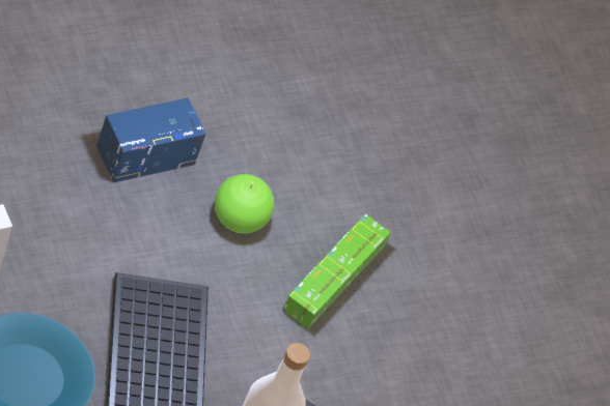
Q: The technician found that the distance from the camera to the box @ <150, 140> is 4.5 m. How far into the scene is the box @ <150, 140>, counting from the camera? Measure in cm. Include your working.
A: Depth = 450.0 cm (as stated)
There's nothing to calculate: the depth is 450.0 cm.
